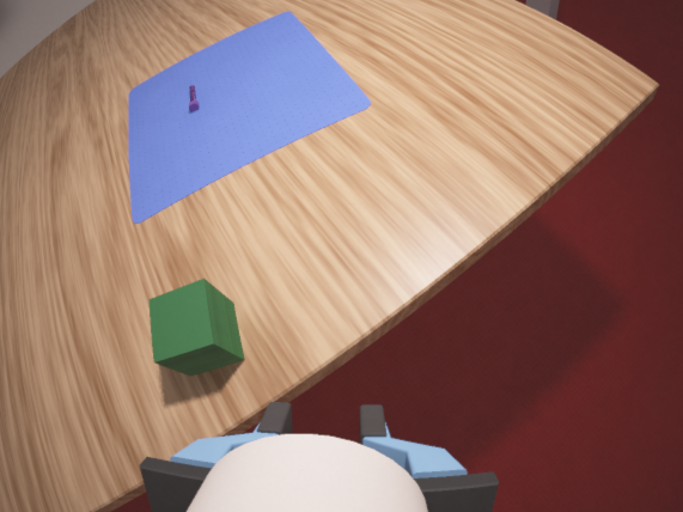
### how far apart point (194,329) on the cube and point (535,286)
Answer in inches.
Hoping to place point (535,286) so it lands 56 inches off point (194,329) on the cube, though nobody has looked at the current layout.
47.4

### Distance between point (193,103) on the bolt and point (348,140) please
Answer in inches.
8.3

